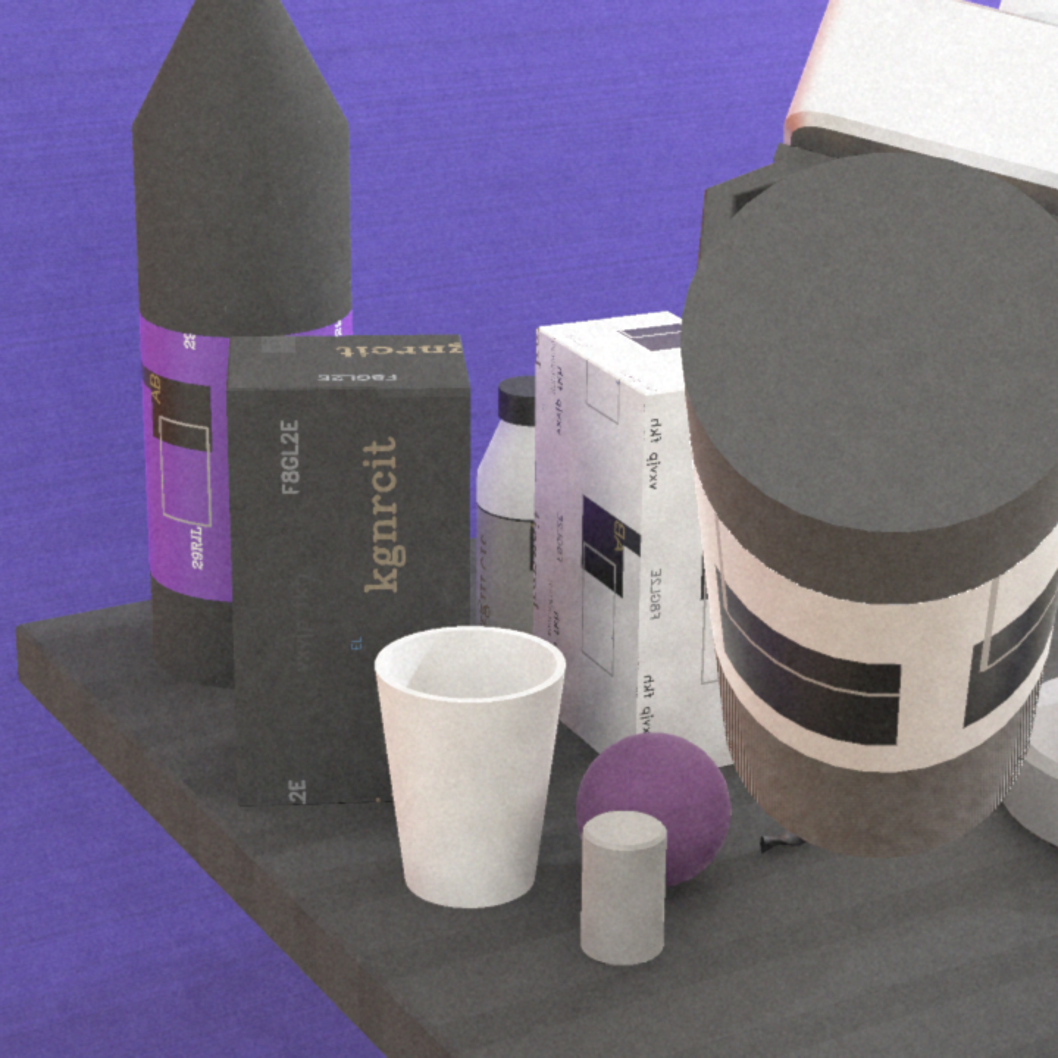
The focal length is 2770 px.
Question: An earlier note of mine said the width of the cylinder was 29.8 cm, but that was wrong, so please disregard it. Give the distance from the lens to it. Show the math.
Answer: Actual span ≈ 2.8 cm
Endpoints: (583, 887), (663, 890)
Span in pixels = √((663 − 583)² + (890 − 887)²) = 80 px
Distance = focal length × actual span ÷ span in pixels = 2770 × 2.8 ÷ 80 = 96.9 cm
